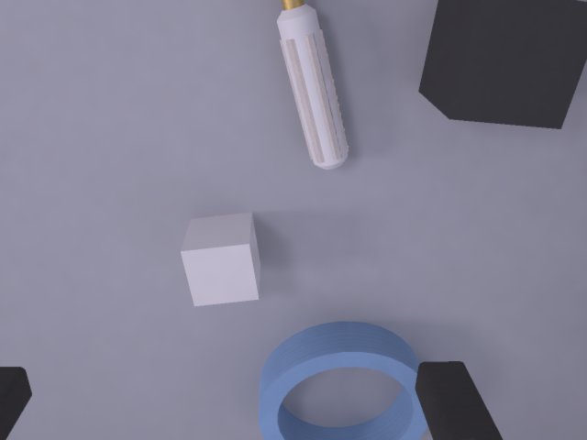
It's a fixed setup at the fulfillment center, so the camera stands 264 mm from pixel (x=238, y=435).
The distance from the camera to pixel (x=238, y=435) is 264 mm.
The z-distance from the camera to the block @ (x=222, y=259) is 181 mm.
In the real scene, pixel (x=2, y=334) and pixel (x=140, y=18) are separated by 159 mm, point to point.
